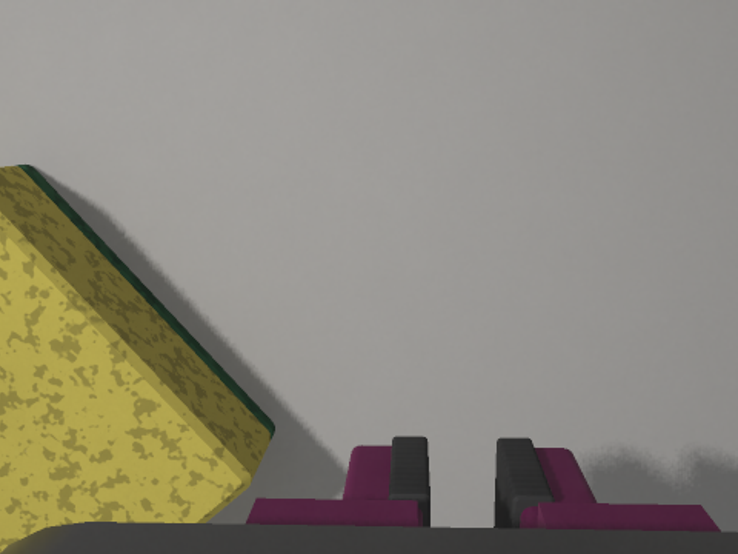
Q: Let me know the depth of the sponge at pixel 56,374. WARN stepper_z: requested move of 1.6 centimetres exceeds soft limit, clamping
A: Looks like 20 centimetres.
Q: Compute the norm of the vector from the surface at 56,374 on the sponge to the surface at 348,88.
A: That's roughly 10.3 centimetres.
